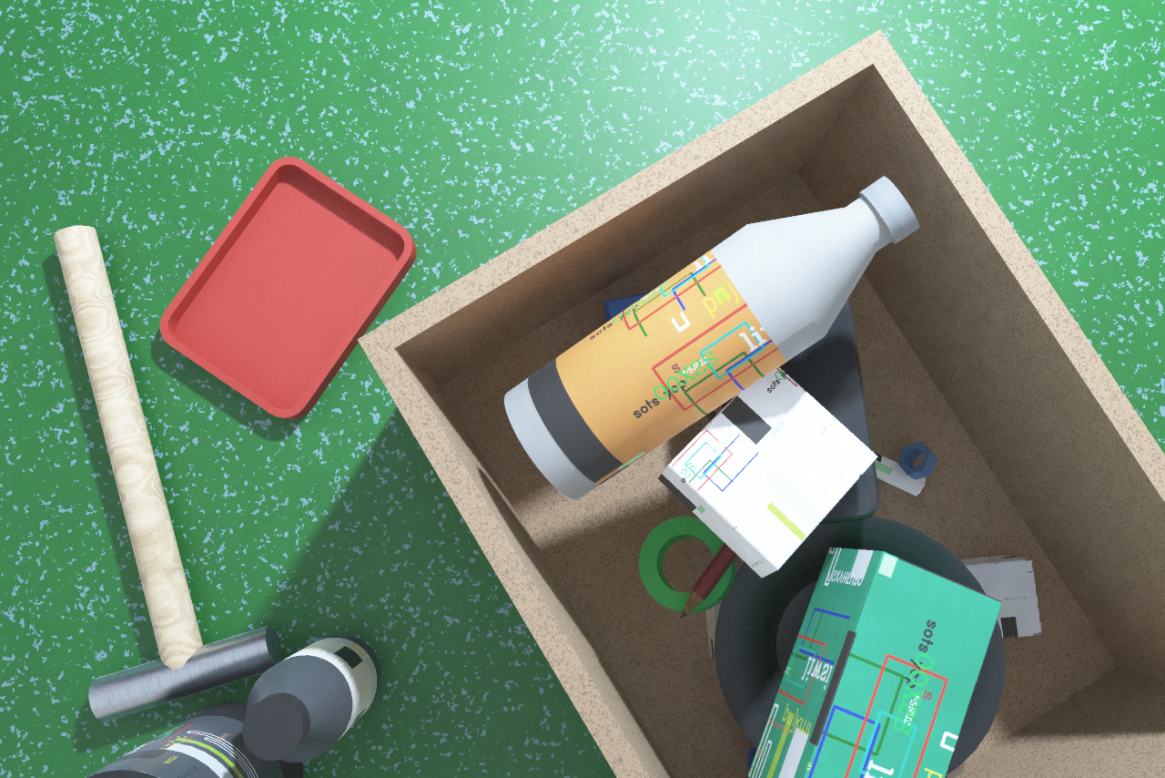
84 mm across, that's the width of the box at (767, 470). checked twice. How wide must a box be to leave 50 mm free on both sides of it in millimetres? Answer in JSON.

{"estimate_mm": 184}

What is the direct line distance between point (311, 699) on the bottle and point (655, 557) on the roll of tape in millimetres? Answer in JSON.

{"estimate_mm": 199}

